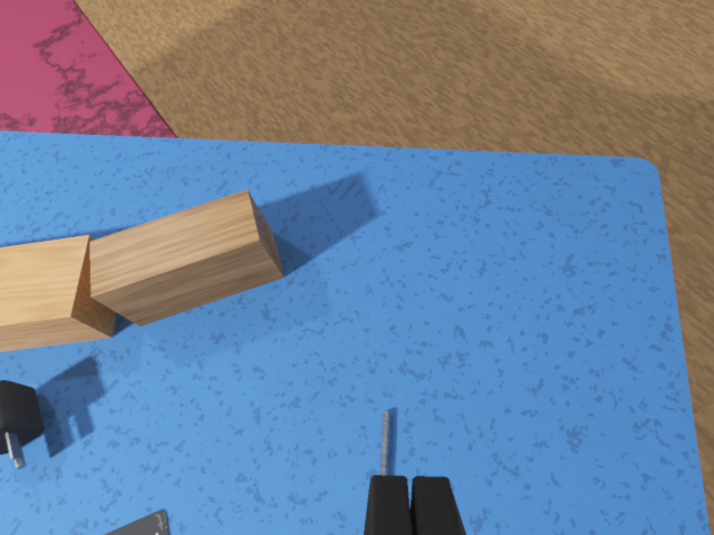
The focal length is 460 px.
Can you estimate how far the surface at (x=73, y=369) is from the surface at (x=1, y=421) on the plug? 5 centimeters.
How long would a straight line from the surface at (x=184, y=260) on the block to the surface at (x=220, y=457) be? 11.7 centimeters.
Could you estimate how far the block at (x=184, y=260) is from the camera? 27.4 centimeters.
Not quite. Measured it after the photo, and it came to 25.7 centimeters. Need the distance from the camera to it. 25.7 centimeters.
